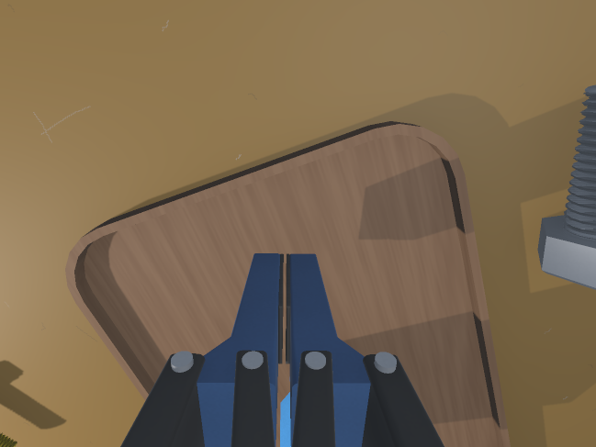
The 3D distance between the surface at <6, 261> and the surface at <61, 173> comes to 52 mm.
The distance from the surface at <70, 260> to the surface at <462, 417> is 212 mm.
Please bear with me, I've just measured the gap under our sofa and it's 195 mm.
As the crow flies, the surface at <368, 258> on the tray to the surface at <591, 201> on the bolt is 82 mm.
